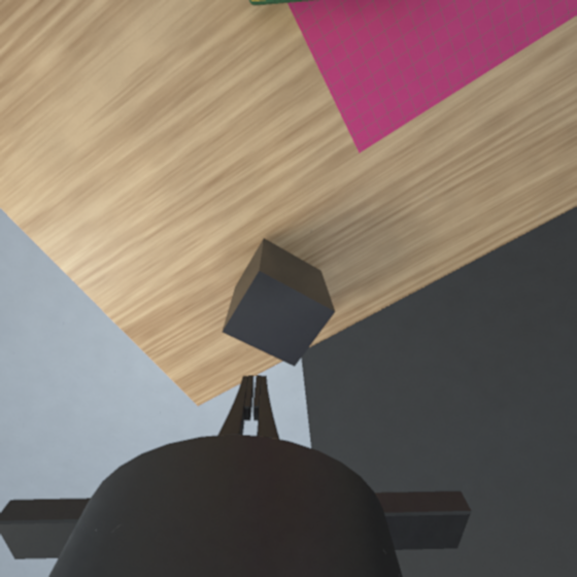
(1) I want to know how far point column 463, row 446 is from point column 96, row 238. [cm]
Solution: about 48.1 centimeters
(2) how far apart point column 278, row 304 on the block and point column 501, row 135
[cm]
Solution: about 19.8 centimeters
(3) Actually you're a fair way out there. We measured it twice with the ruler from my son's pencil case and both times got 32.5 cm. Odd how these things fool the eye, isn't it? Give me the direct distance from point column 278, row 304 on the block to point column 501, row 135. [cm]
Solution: 32.5 centimeters
